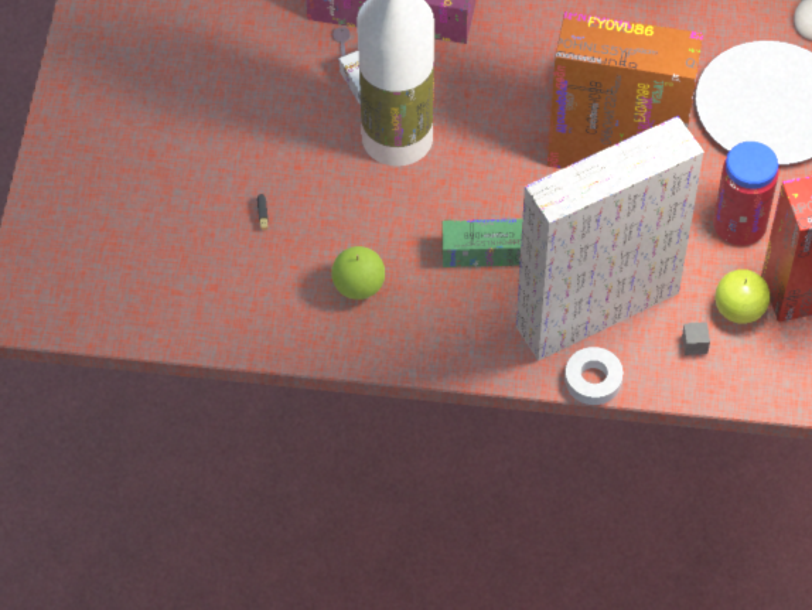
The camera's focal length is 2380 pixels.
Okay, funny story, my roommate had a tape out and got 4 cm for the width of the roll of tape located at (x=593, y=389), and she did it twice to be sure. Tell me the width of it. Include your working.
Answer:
Actual span ≈ 4.0 cm (from the question)
There's nothing to calculate: the width is 4.0 cm.
